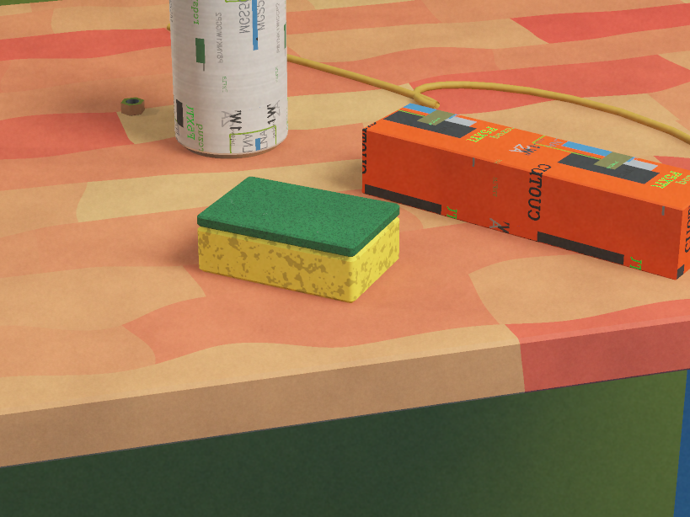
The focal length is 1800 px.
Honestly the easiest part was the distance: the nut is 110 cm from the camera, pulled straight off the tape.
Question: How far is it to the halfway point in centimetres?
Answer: 55 cm

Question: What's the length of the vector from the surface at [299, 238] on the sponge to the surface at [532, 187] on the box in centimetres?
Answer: 13.3 cm

